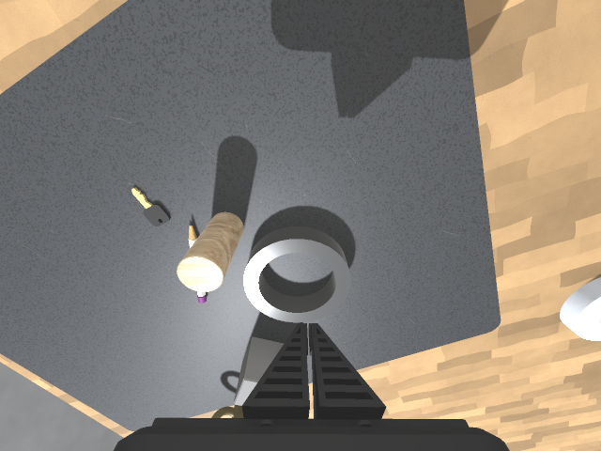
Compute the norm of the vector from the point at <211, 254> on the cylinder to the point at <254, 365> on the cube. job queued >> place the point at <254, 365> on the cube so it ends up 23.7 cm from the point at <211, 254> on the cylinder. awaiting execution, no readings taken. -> That's roughly 17.5 cm.
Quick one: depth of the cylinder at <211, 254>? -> It's roughly 16.3 cm from the lens.
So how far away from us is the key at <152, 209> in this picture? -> It's 21.5 cm away.
